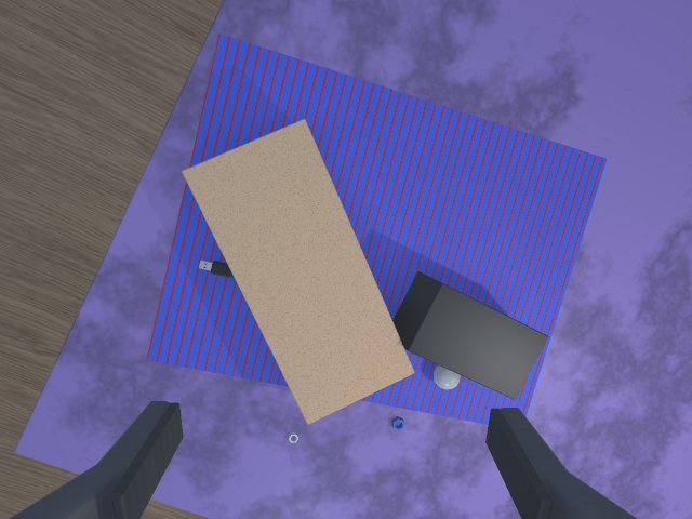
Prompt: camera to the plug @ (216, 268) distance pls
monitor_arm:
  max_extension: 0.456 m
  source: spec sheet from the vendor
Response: 0.399 m

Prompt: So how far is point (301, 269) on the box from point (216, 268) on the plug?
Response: 0.097 m

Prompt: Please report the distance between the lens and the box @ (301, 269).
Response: 0.359 m

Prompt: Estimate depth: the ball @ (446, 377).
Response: 0.431 m

